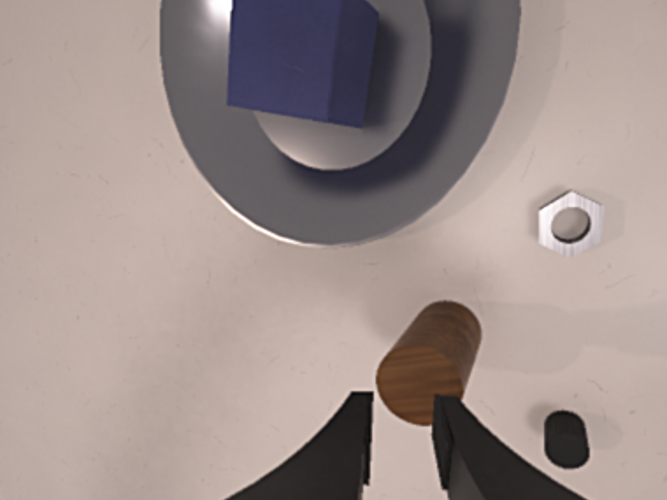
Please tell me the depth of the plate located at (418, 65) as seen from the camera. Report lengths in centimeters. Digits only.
22.2
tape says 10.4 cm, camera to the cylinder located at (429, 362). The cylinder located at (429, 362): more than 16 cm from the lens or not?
No.
